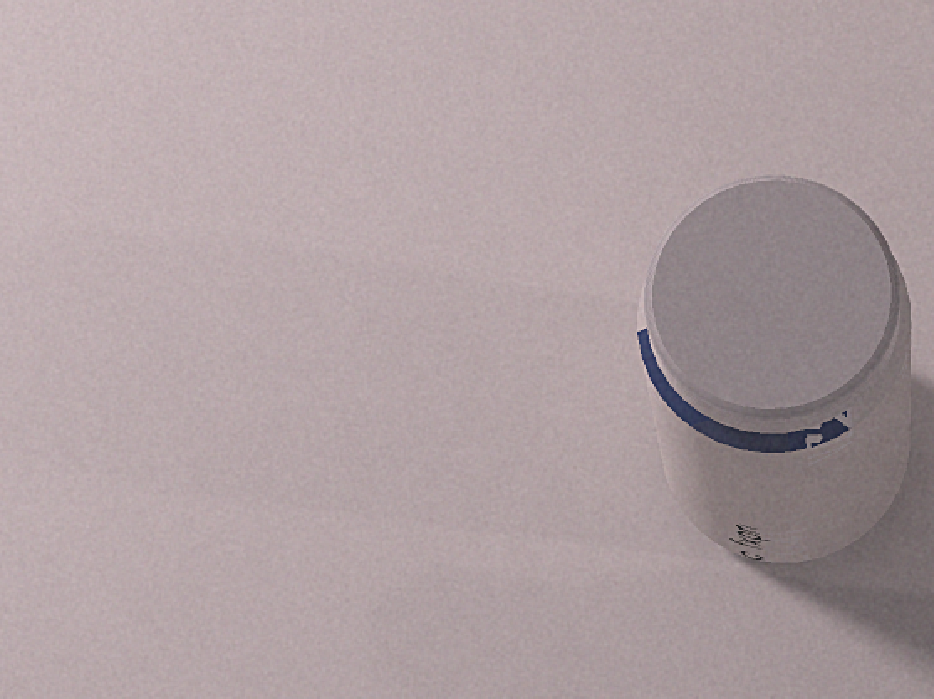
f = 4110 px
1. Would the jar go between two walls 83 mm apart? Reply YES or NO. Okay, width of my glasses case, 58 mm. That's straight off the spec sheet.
YES
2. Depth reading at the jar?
917 mm
